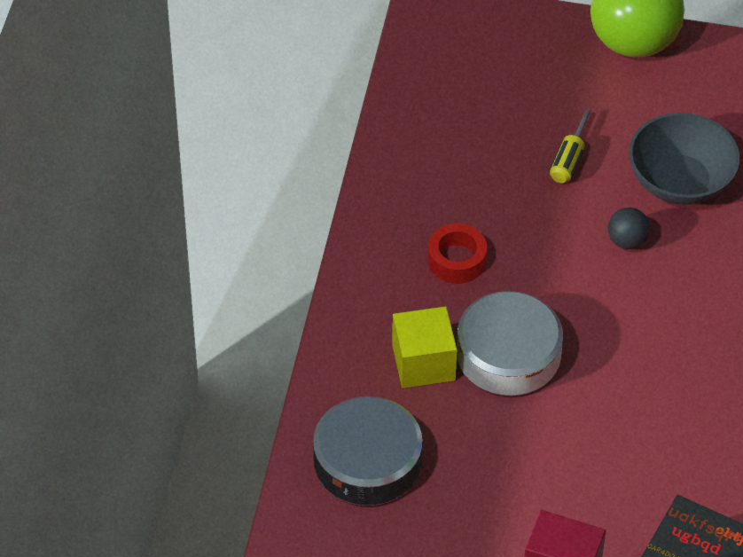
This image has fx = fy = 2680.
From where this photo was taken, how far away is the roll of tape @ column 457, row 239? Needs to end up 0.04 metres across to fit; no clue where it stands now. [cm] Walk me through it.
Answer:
Physical span ≈ 4.8 cm
Endpoints: (428, 253), (486, 253)
Apparent span = 486 - 428 = 58 px
Distance = focal length × physical span / apparent span = 2680 × 4.8 / 58 = 221.8 cm
